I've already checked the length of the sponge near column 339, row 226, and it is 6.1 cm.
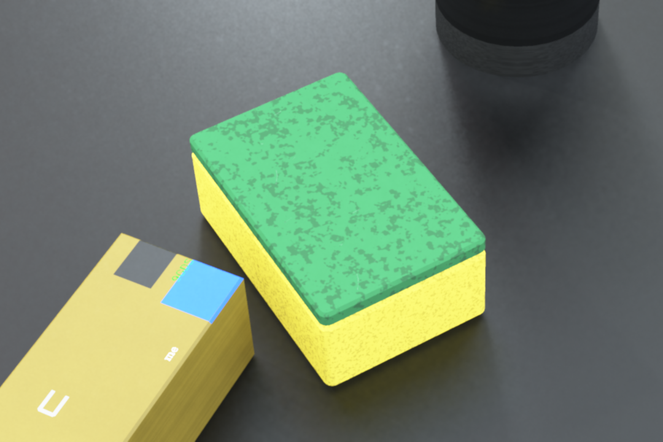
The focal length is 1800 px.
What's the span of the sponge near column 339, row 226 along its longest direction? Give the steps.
True size ≈ 6.1 cm (as stated)
No estimate is needed, so the answer is 6.1 cm.
